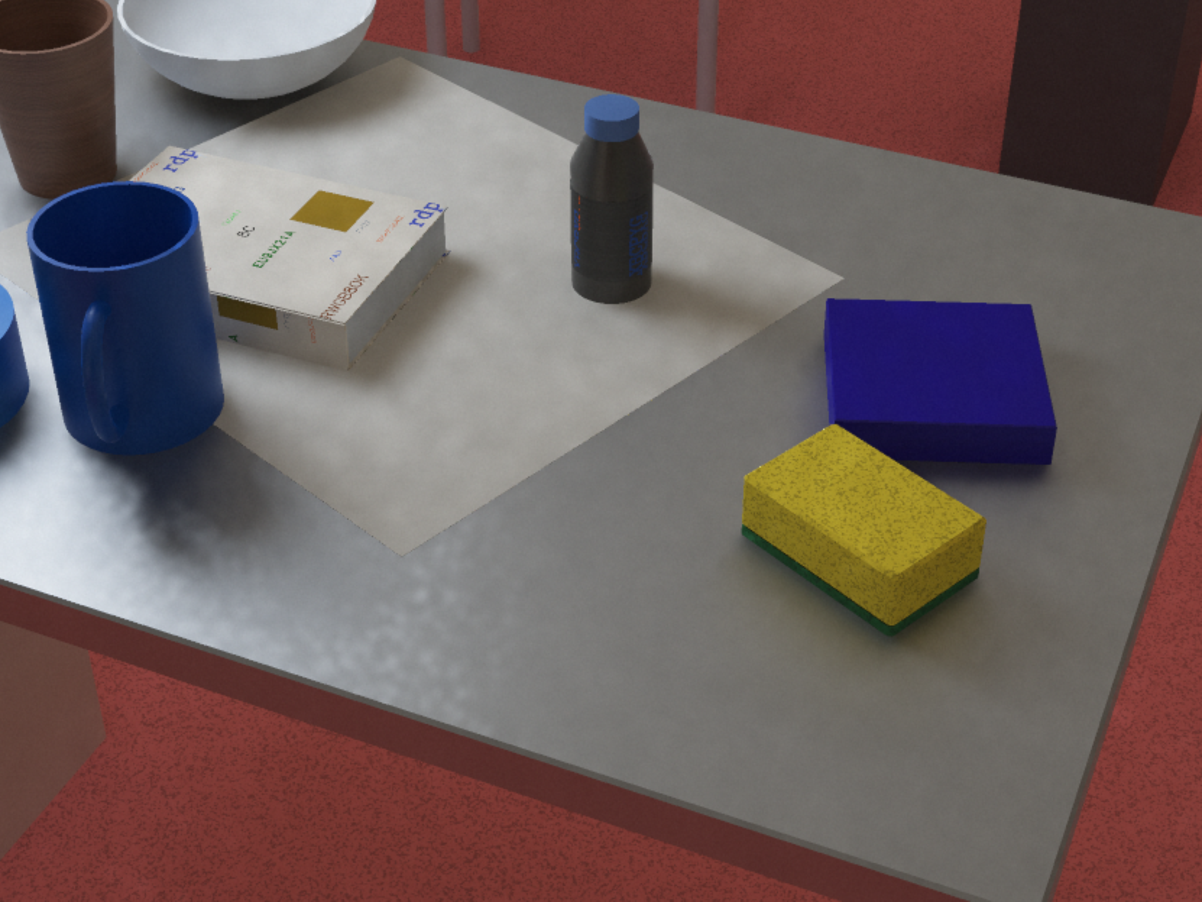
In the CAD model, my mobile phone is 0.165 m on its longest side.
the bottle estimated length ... 0.12 m.
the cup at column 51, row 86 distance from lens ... 1.181 m.
